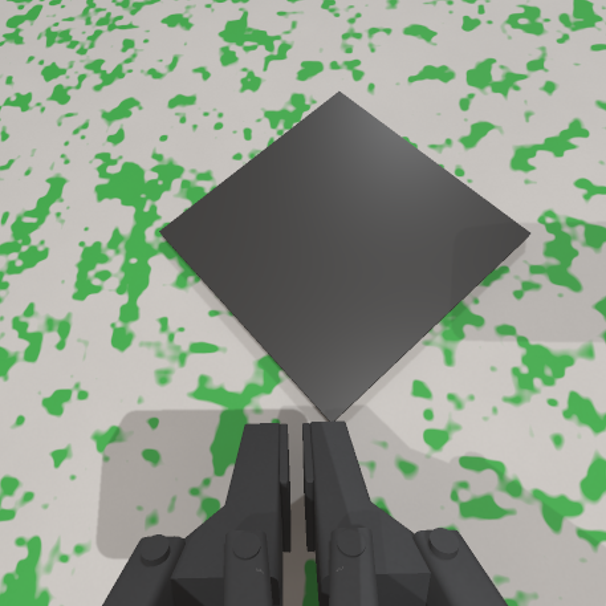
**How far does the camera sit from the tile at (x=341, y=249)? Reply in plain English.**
About 132 millimeters from the camera.

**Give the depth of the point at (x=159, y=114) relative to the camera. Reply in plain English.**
The depth is 160 millimeters.

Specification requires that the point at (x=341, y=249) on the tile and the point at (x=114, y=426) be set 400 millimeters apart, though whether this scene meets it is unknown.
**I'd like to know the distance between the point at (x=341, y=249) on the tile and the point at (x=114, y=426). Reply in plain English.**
Around 83 millimeters.

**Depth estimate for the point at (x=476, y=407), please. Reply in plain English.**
It's about 118 millimeters away.

